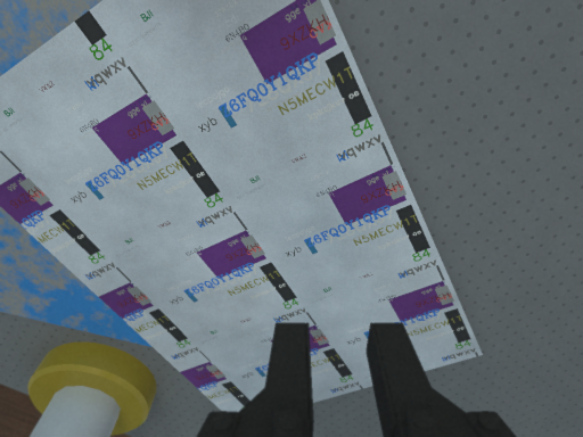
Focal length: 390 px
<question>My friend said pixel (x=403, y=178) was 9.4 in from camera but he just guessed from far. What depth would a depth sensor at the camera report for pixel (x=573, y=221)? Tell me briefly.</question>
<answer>Approximately 8.6 in.</answer>
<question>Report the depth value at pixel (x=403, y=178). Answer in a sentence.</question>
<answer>I'd estimate 8 in.</answer>
